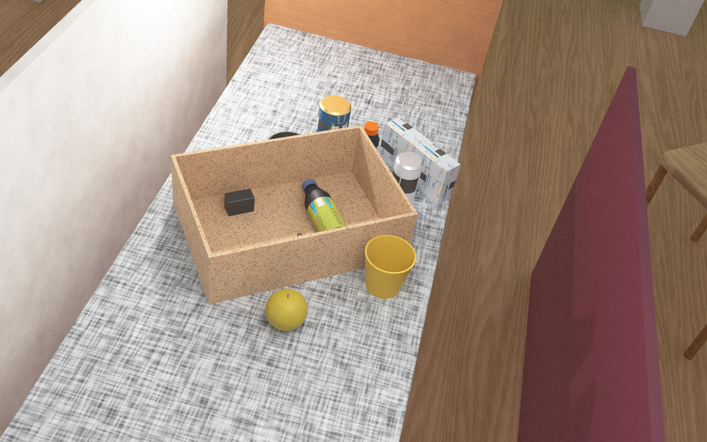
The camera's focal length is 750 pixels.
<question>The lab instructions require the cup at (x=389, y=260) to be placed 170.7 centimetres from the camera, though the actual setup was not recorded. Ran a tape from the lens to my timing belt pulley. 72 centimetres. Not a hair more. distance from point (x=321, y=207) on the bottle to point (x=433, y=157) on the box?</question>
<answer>approx 25.7 centimetres</answer>
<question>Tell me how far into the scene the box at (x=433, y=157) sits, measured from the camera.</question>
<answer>149.2 centimetres from the camera.</answer>
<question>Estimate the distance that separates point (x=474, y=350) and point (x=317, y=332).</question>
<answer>I'd say 96.2 centimetres.</answer>
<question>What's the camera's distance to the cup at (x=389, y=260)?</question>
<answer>136.4 centimetres from the camera.</answer>
